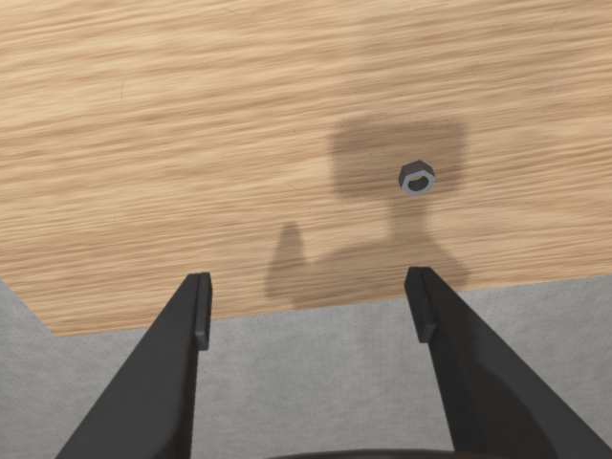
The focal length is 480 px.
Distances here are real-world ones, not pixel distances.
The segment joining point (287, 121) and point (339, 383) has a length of 1.882 meters.
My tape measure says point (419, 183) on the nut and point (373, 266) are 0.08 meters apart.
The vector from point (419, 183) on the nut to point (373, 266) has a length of 0.08 meters.
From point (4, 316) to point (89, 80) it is 1.68 meters.
